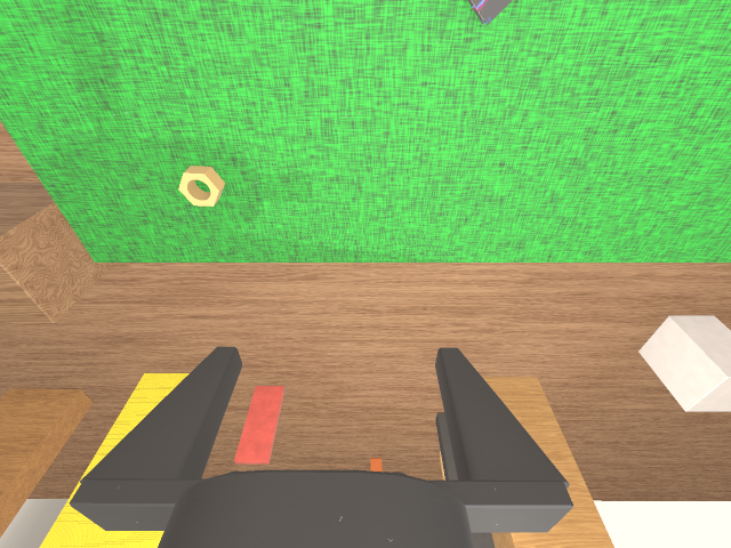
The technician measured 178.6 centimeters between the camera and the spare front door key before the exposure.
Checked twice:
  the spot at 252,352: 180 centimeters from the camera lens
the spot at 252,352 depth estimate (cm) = 180
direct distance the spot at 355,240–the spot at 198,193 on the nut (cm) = 14.4
